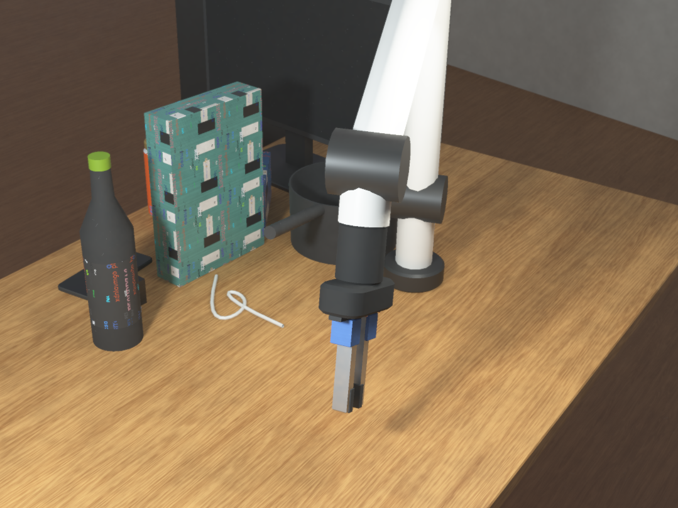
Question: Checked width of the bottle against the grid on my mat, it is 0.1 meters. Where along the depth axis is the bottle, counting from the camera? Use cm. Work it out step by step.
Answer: Real size = 10.0 cm, as given
Endpoints: (82, 254), (135, 248)
Size in pixels = √((135 - 82)² + (254 - 248)²) = 53 px
Focal length ≈ 990 px
Distance from the camera = focal length × real size / size in pixels = 990 × 10.0 / 53 = 186.8 cm
